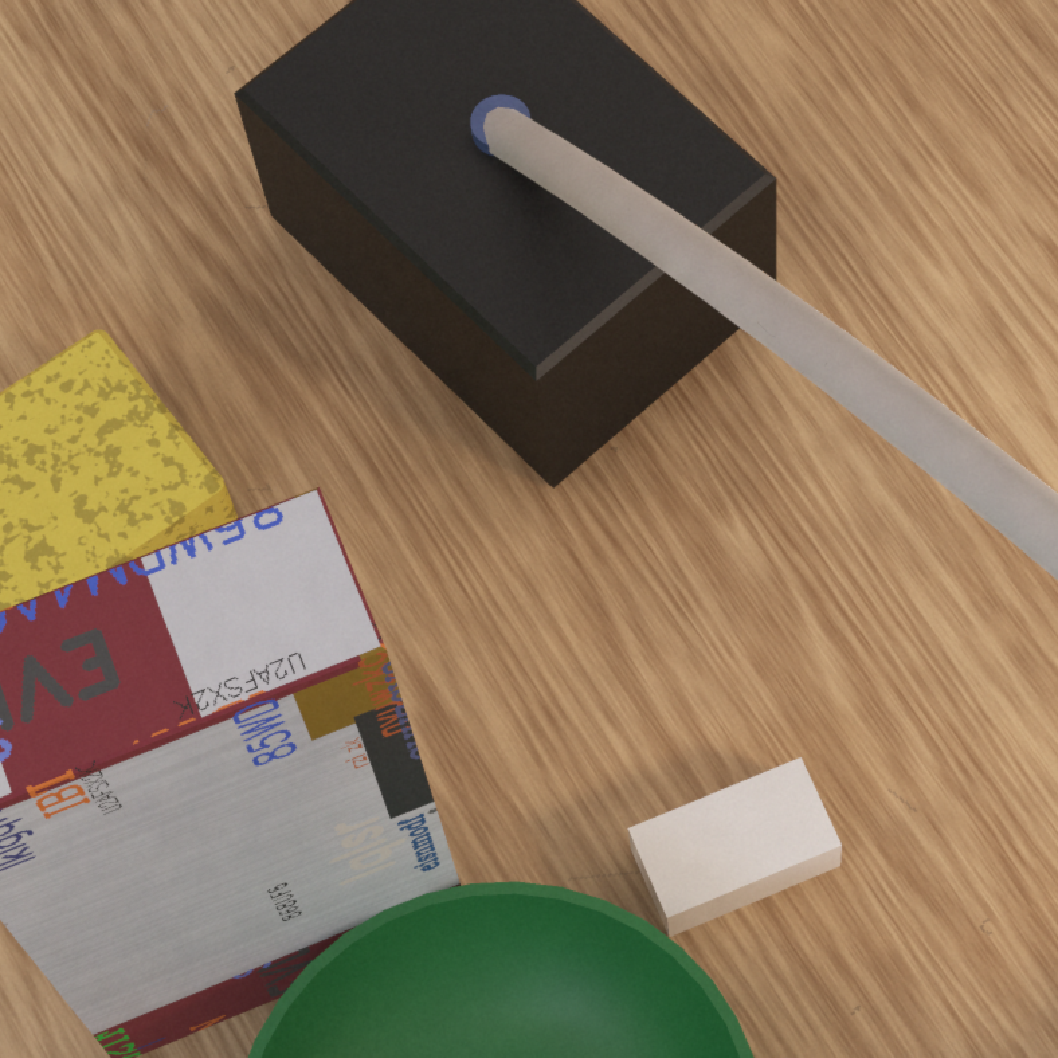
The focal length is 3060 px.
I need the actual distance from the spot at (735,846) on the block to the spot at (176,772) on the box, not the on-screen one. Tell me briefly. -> Estimated: 183 mm.
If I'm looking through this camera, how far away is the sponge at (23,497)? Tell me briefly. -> Close to 766 mm.
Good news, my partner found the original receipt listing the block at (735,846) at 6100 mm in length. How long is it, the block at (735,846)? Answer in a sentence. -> About 47 mm, going by the photo. Is 6100 mm a typo?
